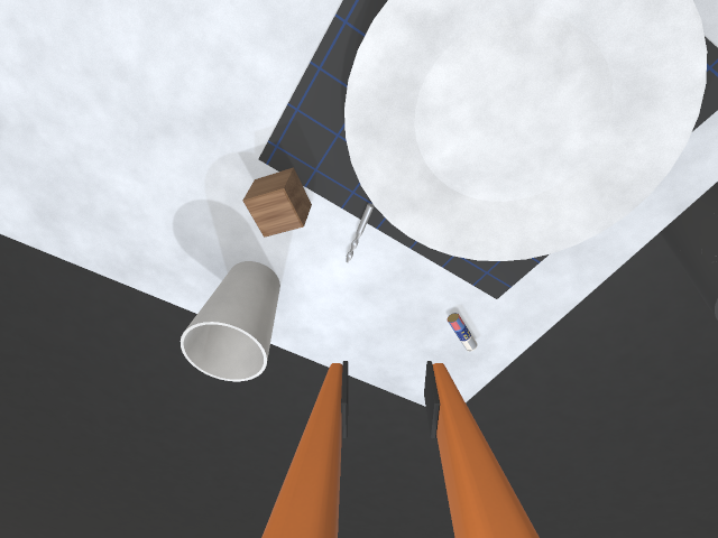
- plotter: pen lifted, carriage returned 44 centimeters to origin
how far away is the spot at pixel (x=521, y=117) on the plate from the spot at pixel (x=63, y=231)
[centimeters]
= 47.1
